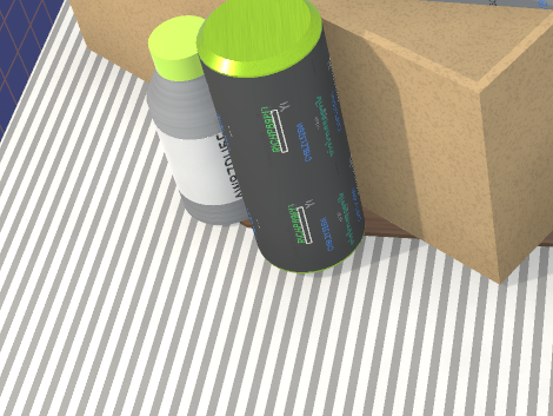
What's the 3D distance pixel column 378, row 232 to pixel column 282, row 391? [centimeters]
roughly 10cm
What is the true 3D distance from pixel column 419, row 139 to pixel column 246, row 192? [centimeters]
roughly 8cm
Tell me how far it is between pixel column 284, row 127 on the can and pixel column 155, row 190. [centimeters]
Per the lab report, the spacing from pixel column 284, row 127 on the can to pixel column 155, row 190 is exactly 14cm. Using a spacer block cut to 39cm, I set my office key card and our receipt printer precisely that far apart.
14cm
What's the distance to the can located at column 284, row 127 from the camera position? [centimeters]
roughly 51cm
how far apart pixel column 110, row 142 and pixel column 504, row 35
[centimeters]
roughly 20cm
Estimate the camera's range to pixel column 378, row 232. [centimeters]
roughly 59cm
